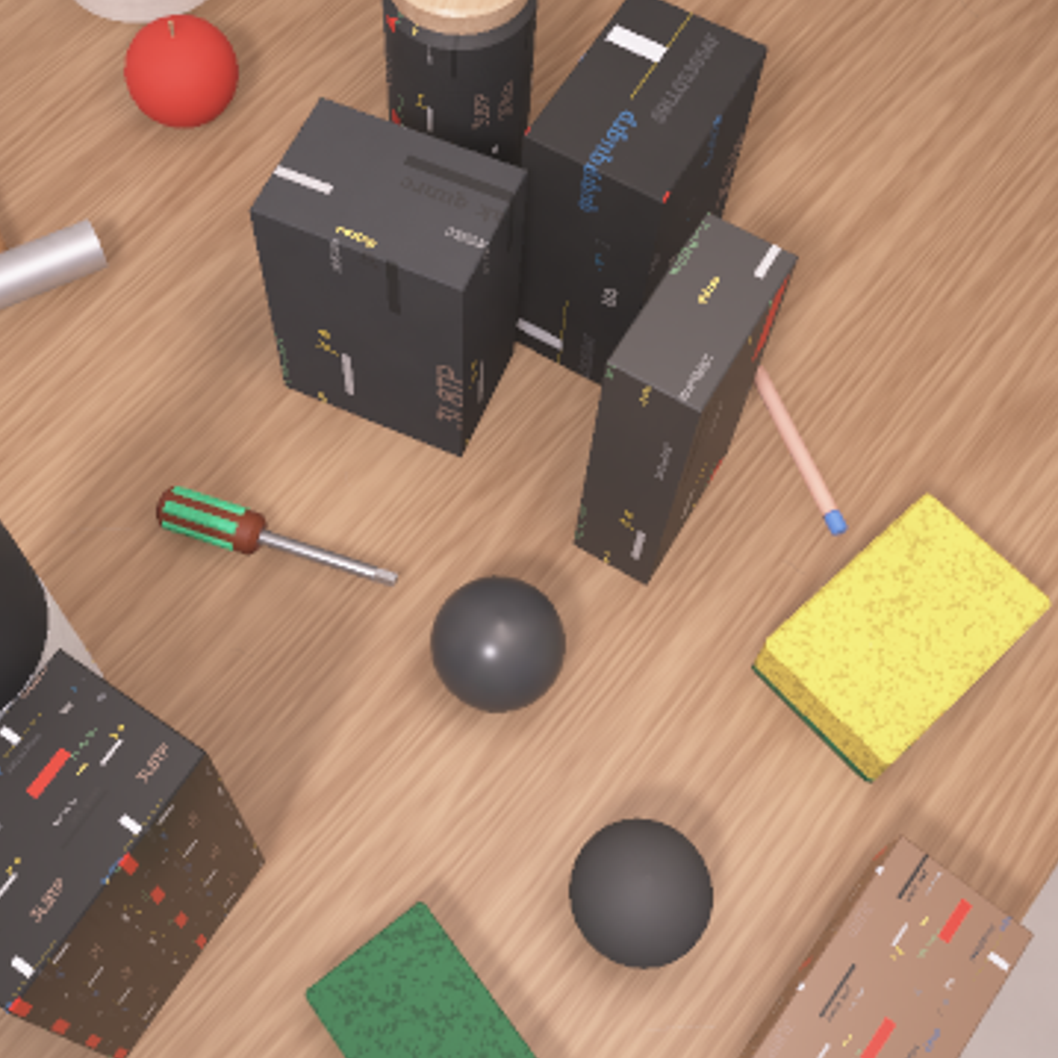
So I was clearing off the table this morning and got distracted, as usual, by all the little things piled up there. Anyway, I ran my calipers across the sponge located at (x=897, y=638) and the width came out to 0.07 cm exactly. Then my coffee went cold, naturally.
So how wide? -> That 0.07 cm doesn't fit this picture. I'd estimate 0.07 metres.
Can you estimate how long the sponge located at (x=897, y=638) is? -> Maybe 0.11 metres.
